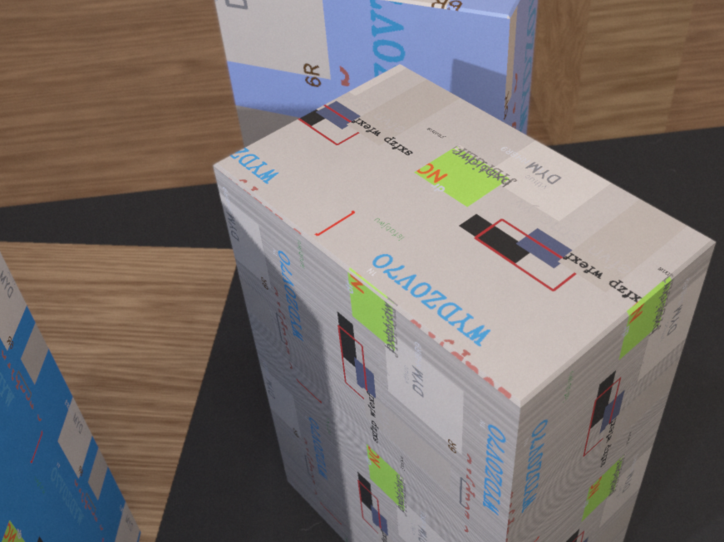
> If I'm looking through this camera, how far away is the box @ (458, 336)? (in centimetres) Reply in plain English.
The range from the camera to the box @ (458, 336) is 18.2 cm.
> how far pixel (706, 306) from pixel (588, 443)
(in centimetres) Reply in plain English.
From pixel (706, 306) to pixel (588, 443) it is 20.3 cm.
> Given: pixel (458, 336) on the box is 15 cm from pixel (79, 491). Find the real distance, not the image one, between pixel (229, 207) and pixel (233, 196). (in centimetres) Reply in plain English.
Measured in 3D, the distance from pixel (229, 207) to pixel (233, 196) is 0.7 cm.
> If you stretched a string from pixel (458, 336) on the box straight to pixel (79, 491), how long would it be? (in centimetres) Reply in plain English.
Going straight from pixel (458, 336) on the box to pixel (79, 491) covers 15 cm.
